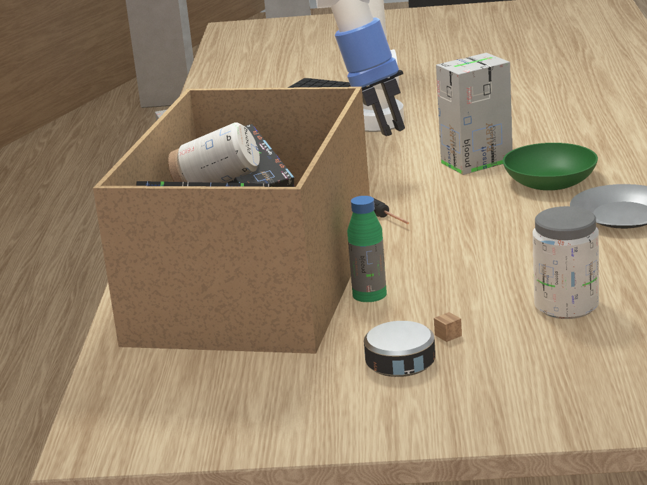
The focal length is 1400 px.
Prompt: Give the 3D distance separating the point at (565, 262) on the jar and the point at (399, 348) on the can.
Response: 24 cm

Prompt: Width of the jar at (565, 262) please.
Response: 8 cm

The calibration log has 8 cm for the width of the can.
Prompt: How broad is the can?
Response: 8 cm

